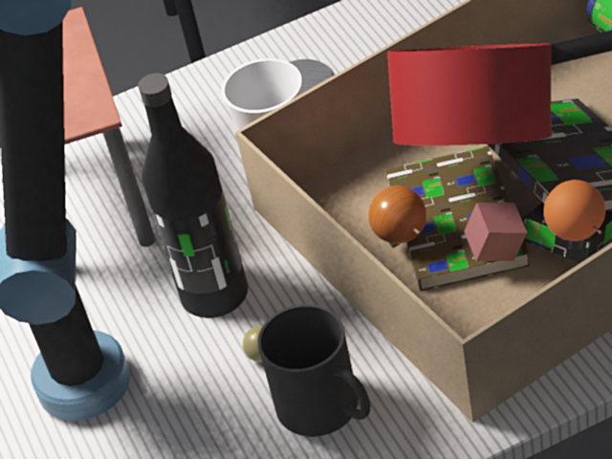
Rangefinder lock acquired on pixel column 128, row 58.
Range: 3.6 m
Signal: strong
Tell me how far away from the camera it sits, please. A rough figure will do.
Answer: It's 3.6 m, as stated.
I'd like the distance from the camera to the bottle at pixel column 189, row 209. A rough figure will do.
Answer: 1.9 m from the camera.
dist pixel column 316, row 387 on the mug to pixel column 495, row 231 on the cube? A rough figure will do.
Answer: Straight line: 0.3 m.
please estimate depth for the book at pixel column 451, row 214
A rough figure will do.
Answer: Depth: 2 m.
